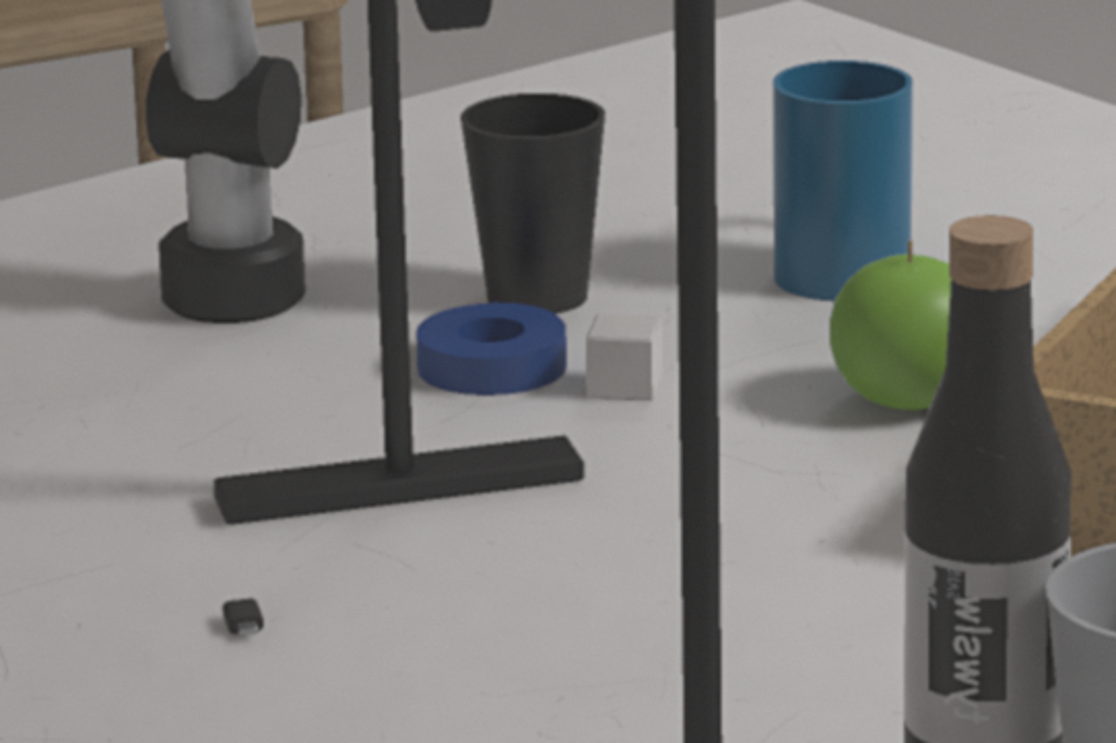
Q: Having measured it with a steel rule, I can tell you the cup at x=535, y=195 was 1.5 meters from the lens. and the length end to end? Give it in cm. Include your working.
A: Depth = 150.0 cm (from the question)
Edge pixels: (516, 303), (535, 93)
Span in pixels = √((535 - 516)² + (303 - 93)²) = 211 px
Focal length ≈ 4170 px
True span = depth × span in pixels / focal length = 150.0 × 211 / 4170 = 7.6 cm
